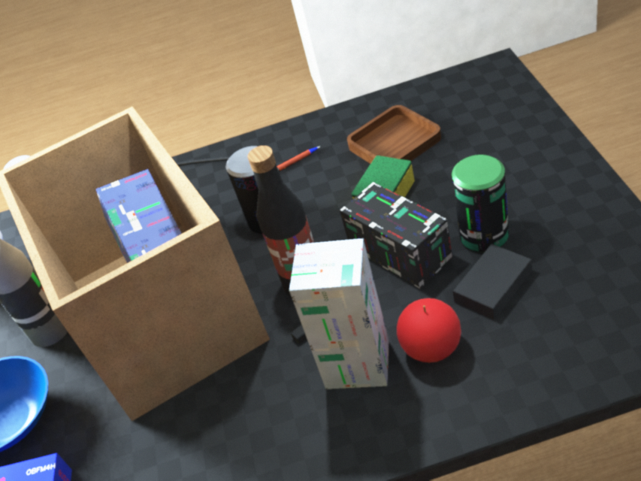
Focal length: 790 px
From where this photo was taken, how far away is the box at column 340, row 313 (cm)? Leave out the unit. 84.8
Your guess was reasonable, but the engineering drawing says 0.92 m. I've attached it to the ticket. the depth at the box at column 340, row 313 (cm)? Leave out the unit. 92
